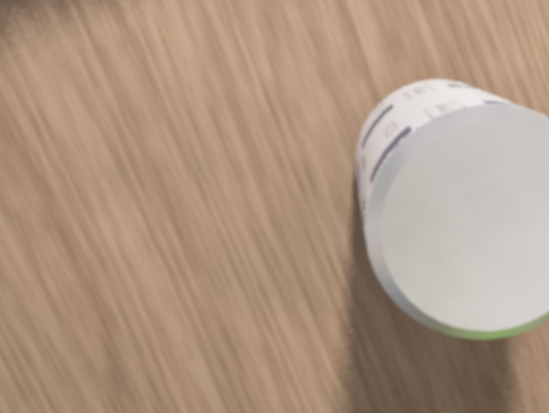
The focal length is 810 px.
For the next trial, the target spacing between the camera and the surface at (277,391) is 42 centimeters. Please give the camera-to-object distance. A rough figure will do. Approximately 36 centimeters
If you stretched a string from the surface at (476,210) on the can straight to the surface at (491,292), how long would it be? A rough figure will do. Approximately 2 centimeters
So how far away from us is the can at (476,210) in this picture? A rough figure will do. Approximately 21 centimeters
